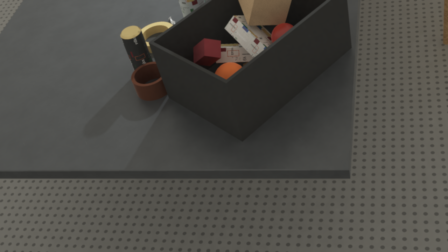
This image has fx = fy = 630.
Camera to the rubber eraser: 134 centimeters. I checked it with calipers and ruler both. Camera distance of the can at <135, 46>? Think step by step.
True size ≈ 9.9 cm
Edge pixels: (128, 26), (143, 64)
Size in the image = sqrt((143 - 128)^2 + (64 - 26)^2) = 41 px
Depth = focal length * true size / size in the image = 630 * 9.9 / 41 = 152.1 cm
